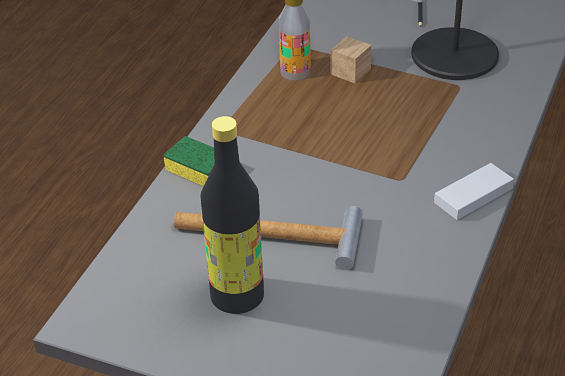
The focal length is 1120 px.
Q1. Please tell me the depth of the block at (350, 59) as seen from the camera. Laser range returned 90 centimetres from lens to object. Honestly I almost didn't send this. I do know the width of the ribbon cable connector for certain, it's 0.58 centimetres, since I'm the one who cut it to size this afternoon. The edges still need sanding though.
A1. 90 centimetres

